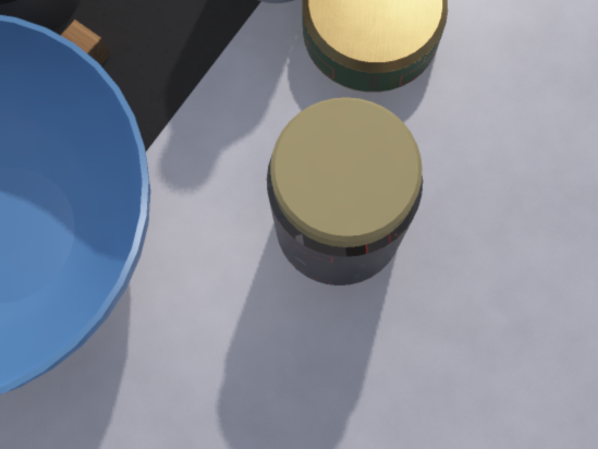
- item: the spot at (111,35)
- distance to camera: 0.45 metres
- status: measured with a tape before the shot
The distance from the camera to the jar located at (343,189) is 0.31 metres.
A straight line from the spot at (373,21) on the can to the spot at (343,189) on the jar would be 0.14 metres long.
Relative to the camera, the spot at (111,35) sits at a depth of 0.45 metres.
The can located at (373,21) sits 0.41 metres from the camera.
